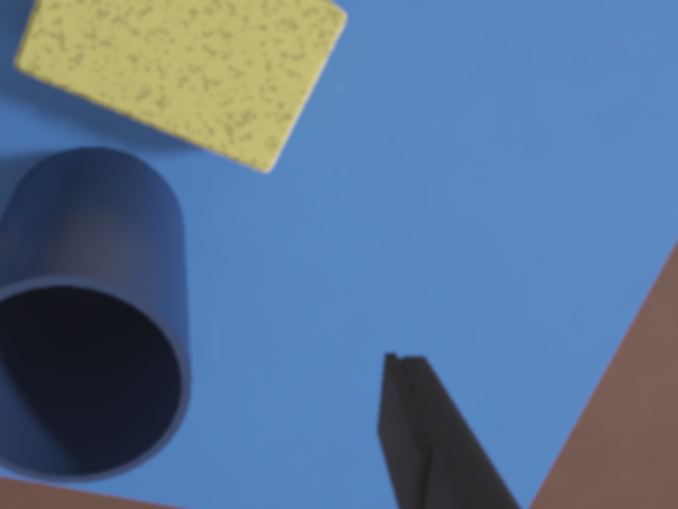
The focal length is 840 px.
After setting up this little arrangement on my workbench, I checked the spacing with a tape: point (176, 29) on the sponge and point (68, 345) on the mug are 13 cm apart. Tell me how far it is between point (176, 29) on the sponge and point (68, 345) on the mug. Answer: 13 cm.
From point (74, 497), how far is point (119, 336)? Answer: Approximately 12 cm.
